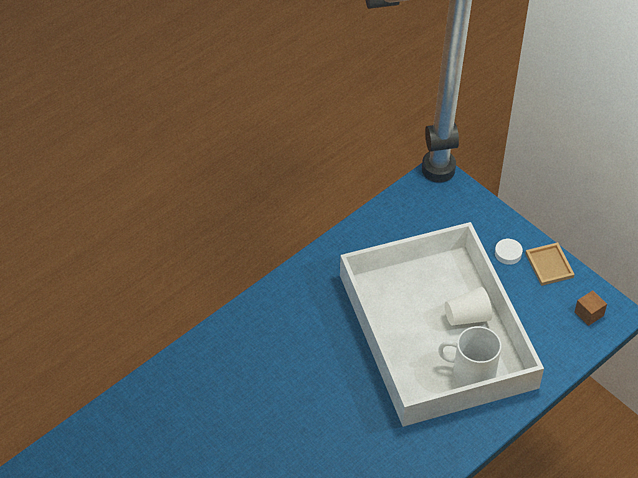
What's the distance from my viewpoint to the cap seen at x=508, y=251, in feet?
10.5 ft

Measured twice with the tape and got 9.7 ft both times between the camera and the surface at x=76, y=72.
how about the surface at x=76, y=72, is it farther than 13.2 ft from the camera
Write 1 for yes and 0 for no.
0

